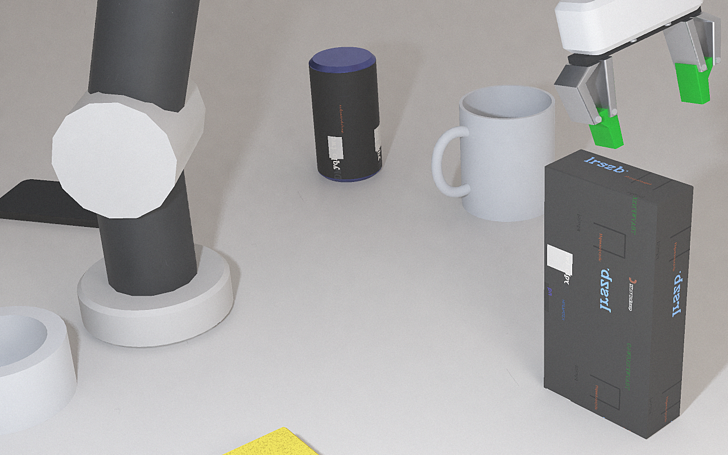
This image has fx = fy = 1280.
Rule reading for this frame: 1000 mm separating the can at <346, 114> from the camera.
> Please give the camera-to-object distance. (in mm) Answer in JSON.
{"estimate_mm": 1000}
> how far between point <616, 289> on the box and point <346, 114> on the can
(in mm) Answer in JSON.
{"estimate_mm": 373}
